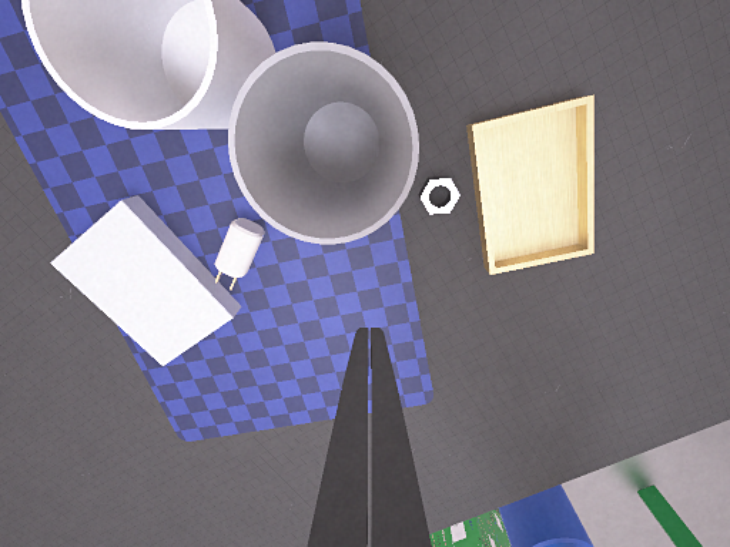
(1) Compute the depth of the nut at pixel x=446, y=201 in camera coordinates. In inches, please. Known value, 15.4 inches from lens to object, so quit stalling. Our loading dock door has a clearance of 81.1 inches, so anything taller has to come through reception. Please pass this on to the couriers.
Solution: The answer is 15.4 inches.
